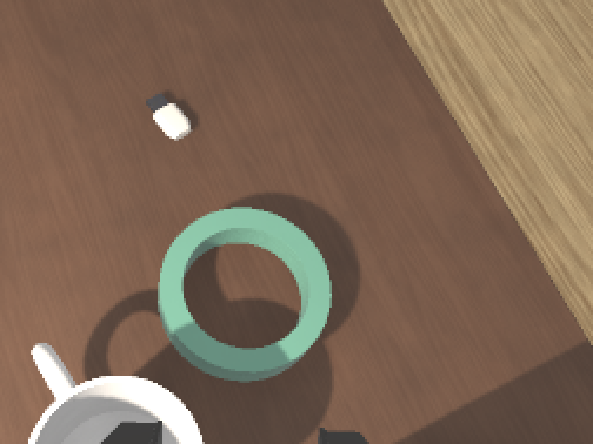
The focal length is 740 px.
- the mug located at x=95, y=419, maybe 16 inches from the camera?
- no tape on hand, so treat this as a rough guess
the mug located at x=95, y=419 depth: 16.1 inches.
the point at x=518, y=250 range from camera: 20.2 inches.
